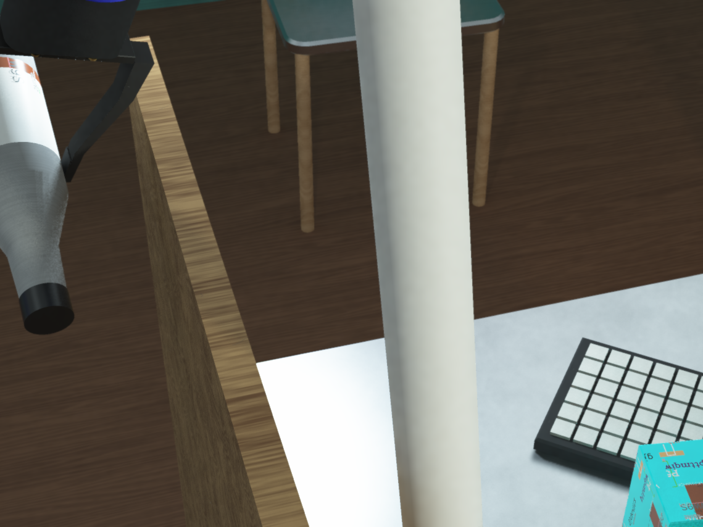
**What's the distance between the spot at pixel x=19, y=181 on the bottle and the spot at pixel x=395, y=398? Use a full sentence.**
The segment joining the spot at pixel x=19, y=181 on the bottle and the spot at pixel x=395, y=398 has a length of 0.33 metres.

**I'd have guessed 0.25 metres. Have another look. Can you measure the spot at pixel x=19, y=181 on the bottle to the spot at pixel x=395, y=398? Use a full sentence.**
Between the spot at pixel x=19, y=181 on the bottle and the spot at pixel x=395, y=398, the distance is 0.33 metres.

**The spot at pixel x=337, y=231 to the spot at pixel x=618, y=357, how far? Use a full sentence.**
The segment joining the spot at pixel x=337, y=231 and the spot at pixel x=618, y=357 has a length of 1.677 metres.

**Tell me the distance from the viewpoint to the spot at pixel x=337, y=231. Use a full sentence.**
The camera sees the spot at pixel x=337, y=231 at a depth of 2.738 metres.

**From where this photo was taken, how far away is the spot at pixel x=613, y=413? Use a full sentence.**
The distance from the camera to the spot at pixel x=613, y=413 is 1.038 metres.

